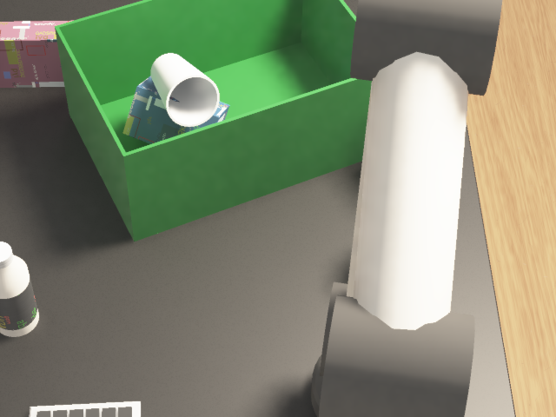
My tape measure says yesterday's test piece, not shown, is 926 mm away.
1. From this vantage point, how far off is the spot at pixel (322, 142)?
The camera is separated from the spot at pixel (322, 142) by 1583 mm.
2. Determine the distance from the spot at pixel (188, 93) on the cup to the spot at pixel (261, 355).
The distance from the spot at pixel (188, 93) on the cup to the spot at pixel (261, 355) is 377 mm.
